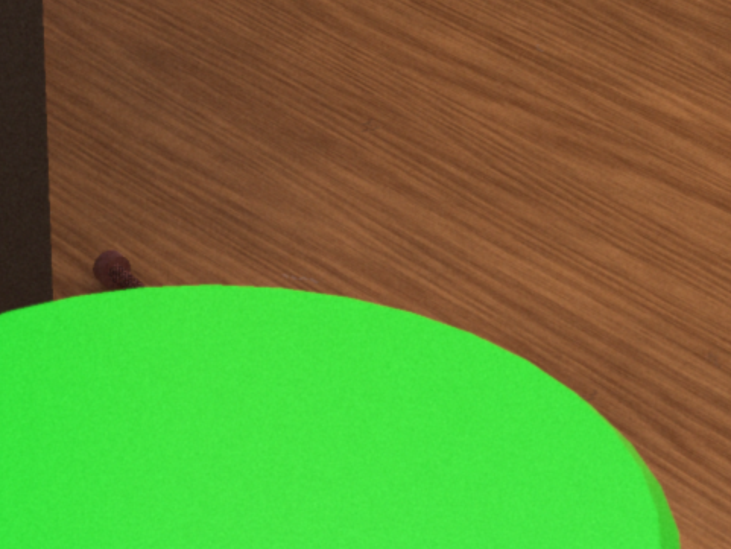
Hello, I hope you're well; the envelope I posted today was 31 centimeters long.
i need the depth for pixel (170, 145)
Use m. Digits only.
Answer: 0.499
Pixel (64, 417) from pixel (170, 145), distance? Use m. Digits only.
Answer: 0.256
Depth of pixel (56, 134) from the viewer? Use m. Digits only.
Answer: 0.501
